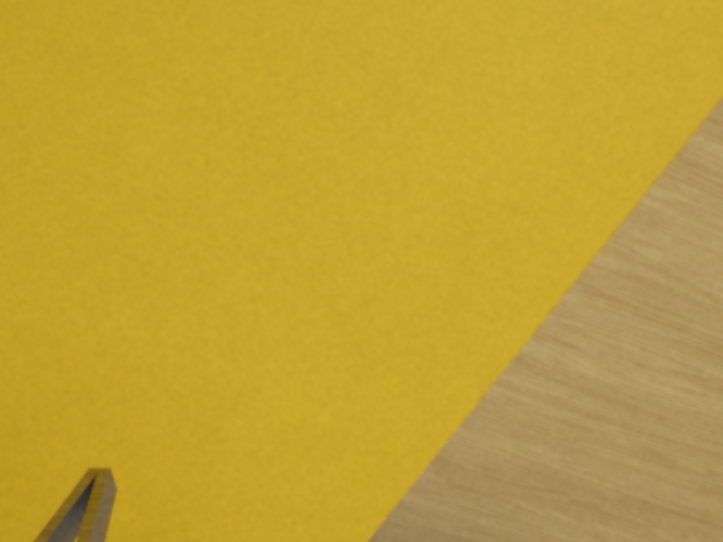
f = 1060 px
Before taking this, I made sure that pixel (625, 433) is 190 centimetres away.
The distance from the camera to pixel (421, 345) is 59.7 centimetres.
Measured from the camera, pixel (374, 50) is 46.9 centimetres away.
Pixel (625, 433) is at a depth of 190 centimetres.
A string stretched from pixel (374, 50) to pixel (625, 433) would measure 155.6 centimetres.
